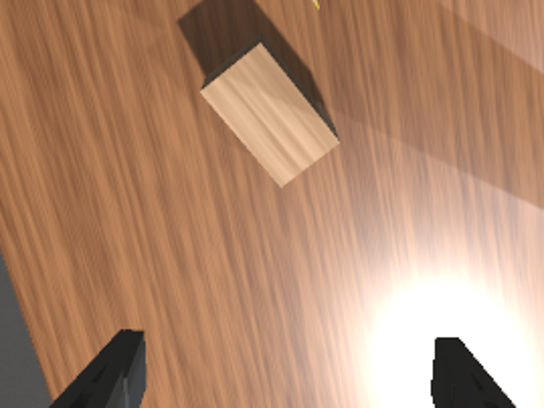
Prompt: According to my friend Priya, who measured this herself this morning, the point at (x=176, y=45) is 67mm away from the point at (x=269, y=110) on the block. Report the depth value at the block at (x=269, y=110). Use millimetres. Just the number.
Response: 389

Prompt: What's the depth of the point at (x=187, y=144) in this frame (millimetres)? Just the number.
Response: 435

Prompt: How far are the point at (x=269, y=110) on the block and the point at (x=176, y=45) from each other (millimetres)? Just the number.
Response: 67

